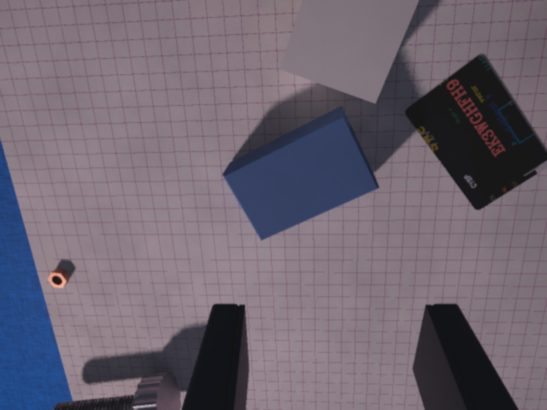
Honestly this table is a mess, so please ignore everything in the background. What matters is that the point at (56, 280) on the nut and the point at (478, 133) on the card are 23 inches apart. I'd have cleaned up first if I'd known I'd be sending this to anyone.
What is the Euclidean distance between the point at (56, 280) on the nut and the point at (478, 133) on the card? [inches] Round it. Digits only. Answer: 23
